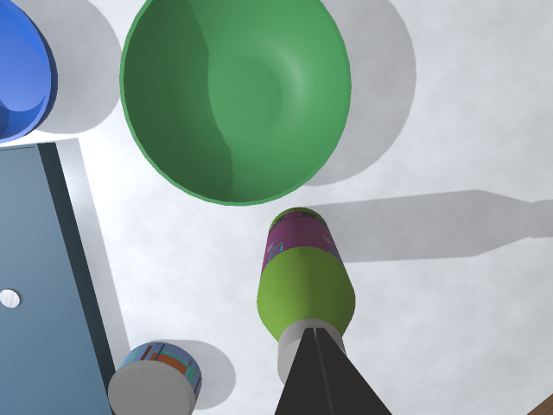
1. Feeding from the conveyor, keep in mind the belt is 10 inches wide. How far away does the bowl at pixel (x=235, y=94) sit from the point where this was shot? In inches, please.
The distance between the lens and the bowl at pixel (x=235, y=94) is 10.4 inches.
